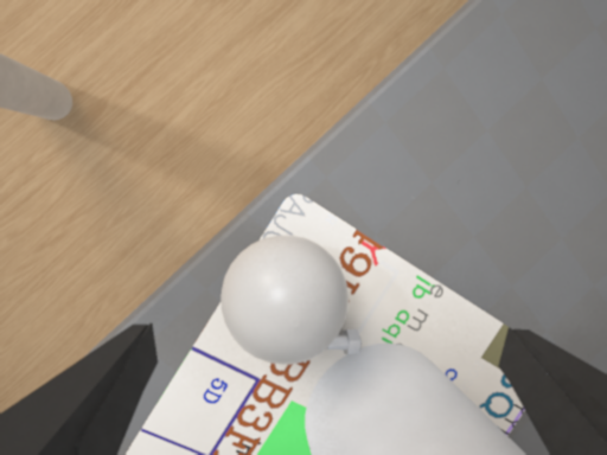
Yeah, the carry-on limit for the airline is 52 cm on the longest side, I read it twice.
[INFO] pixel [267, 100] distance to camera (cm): 94
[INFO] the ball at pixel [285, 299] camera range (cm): 14
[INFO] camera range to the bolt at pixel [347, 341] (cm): 20
